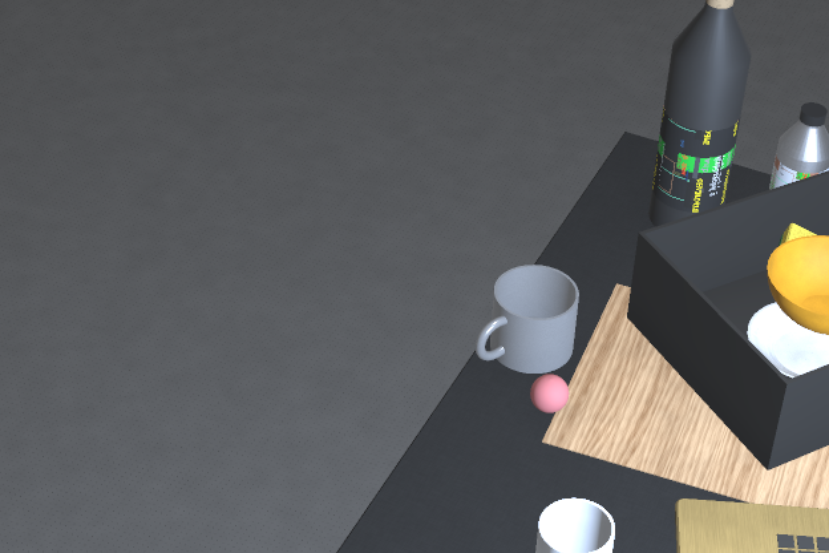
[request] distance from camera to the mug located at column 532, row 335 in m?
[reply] Roughly 1.77 m from the viewpoint.
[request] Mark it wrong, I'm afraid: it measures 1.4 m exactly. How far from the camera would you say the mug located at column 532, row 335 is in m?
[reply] The answer is 1.4 m.
